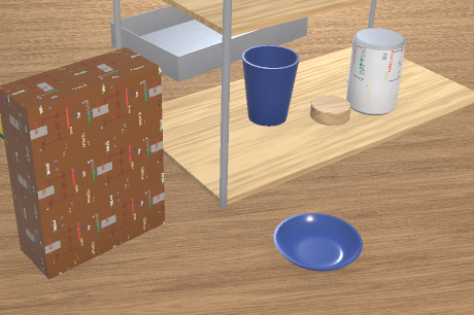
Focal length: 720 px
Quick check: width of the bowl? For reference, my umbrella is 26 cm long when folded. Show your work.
Distance from the camera ≈ 77.8 cm
Opposite edges: (274, 242), (362, 242)
Size in the image = 362 − 274 = 88 px
Actual size = distance from the camera × size in the image / focal length = 77.8 × 88 / 720 = 9.5 cm
